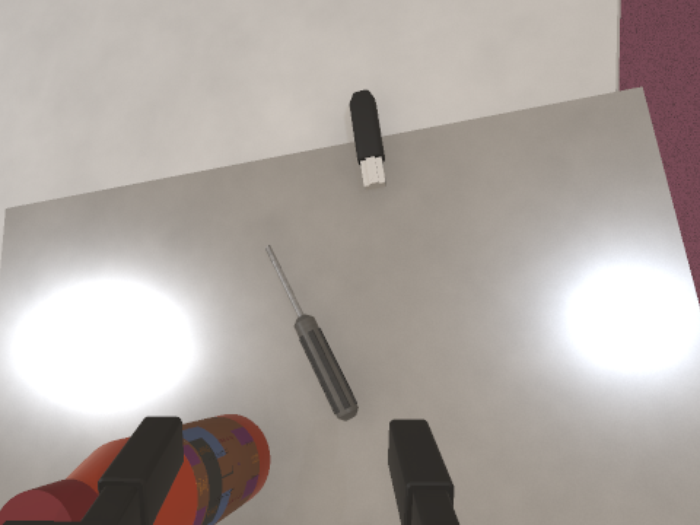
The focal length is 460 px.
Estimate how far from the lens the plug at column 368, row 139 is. 252 mm
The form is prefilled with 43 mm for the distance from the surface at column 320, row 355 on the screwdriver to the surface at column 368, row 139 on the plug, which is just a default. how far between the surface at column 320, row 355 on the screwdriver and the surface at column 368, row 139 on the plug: 118 mm
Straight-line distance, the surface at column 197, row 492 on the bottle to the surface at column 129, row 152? 226 mm
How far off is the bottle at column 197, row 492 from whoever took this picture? 169 mm
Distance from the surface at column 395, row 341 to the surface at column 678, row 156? 1006 mm
